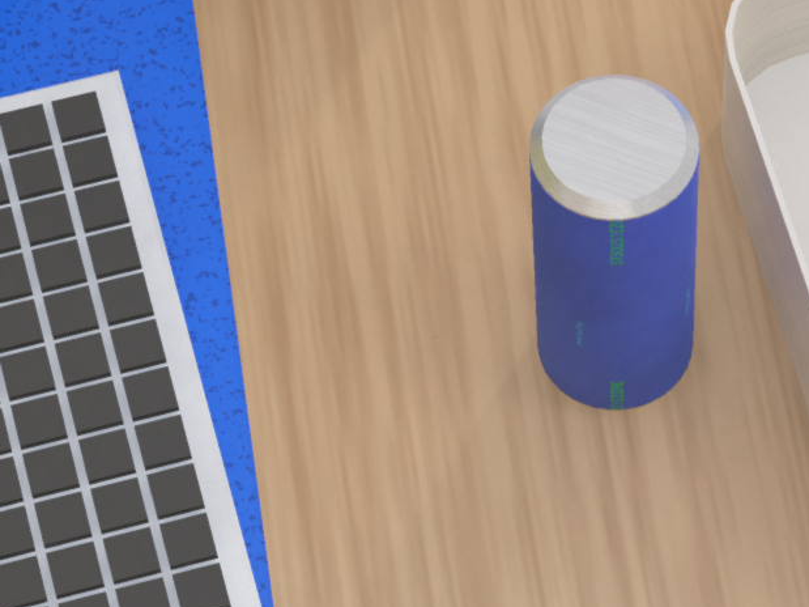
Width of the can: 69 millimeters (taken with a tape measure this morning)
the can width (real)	69 millimeters
